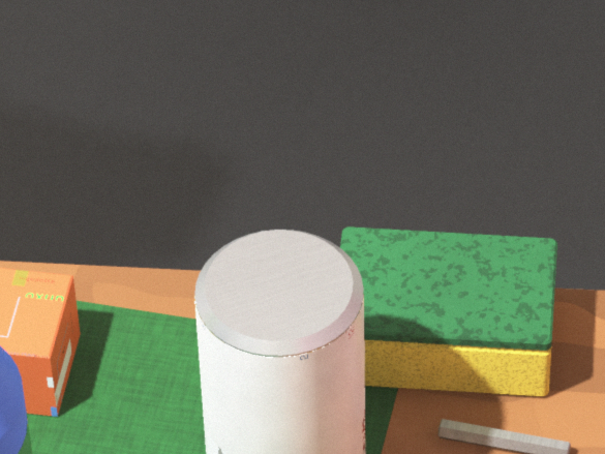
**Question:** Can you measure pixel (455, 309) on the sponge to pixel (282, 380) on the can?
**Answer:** Approximately 13.5 centimetres

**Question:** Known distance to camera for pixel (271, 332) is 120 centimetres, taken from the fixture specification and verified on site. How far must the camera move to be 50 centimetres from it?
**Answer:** 70 centimetres

